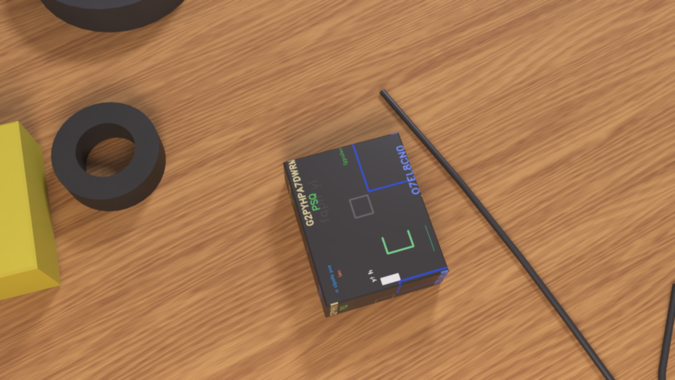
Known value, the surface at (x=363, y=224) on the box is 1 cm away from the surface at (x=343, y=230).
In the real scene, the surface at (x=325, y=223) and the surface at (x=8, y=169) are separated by 15 cm, point to point.
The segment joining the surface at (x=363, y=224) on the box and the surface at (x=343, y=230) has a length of 1 cm.
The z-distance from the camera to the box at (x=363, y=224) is 34 cm.
